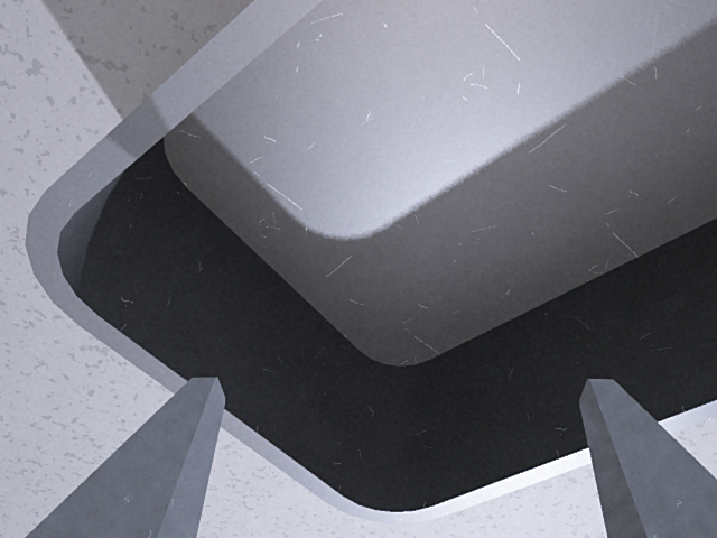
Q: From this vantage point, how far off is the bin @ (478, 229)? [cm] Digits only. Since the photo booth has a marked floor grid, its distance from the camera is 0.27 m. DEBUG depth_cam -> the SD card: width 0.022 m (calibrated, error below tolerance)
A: 27
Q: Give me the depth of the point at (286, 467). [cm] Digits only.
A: 24.2
